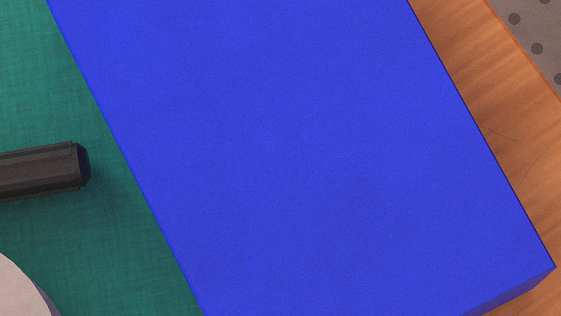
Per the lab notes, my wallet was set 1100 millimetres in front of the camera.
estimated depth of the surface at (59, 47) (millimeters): 643
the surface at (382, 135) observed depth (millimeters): 577
